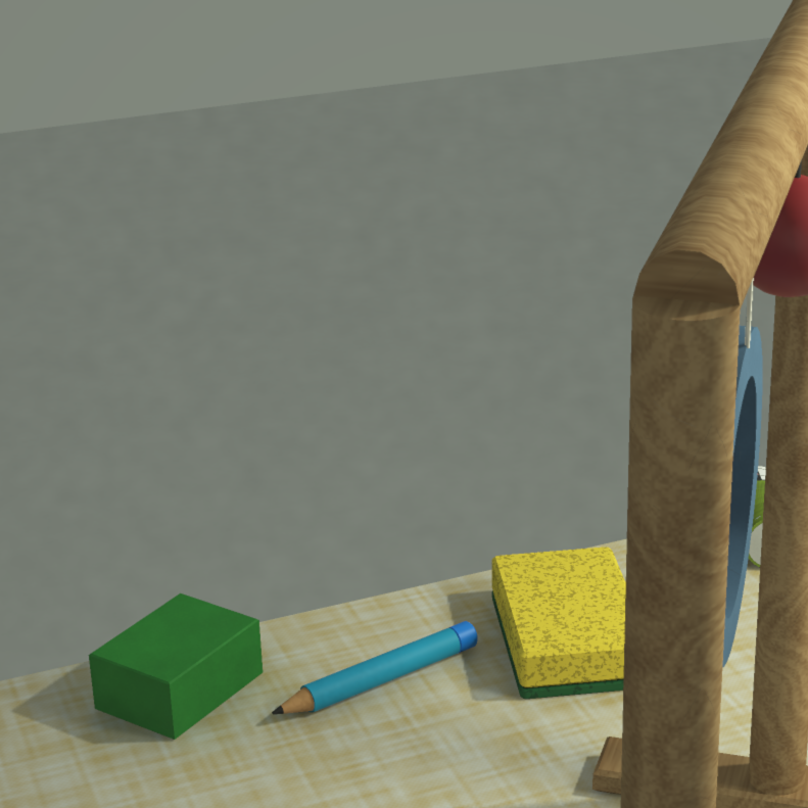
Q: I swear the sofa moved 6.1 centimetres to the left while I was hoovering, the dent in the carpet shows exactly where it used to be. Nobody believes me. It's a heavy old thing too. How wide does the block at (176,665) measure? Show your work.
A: Depth ≈ 92.1 cm
Endpoints: (145, 617), (209, 712)
Span in the image = √((209 − 145)² + (712 − 617)²) = 115 px
Focal length ≈ 1910 px
True span = depth × span in the image ÷ focal length = 92.1 × 115 ÷ 1910 = 5.5 cm
